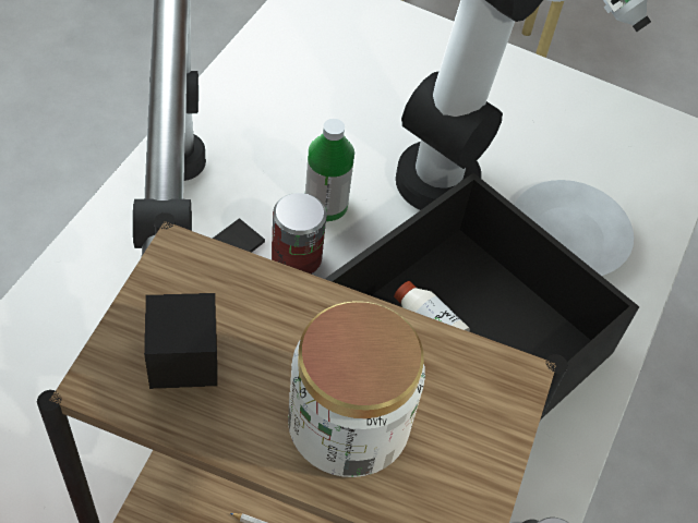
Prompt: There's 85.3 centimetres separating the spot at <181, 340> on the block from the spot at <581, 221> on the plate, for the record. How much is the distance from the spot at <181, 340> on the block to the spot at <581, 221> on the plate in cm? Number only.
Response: 85.3

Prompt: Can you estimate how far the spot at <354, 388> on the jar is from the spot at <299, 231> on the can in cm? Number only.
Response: 65.8

